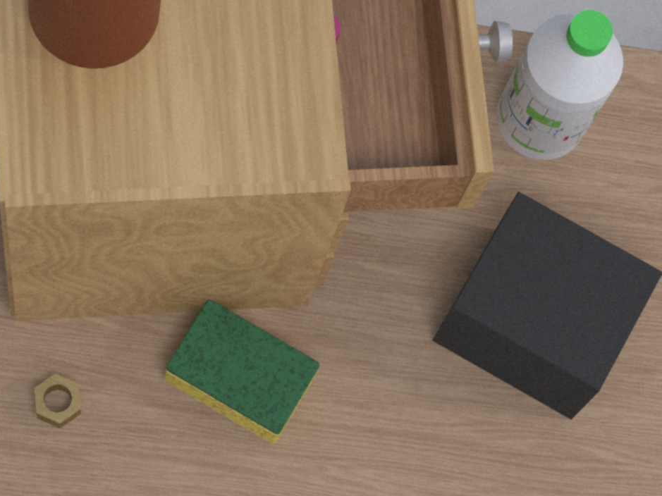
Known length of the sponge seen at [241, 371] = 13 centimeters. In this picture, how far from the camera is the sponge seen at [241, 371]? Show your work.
Physical span = 13.0 cm, as given
Edge pixels: (183, 337), (298, 404)
Span in the image = sqrt((298 - 183)**2 + (404 - 337)**2) = 133 px
Focal length ~ 2180 px
Depth = focal length * physical span / span in the image = 2180 * 13.0 / 133 = 213.1 cm
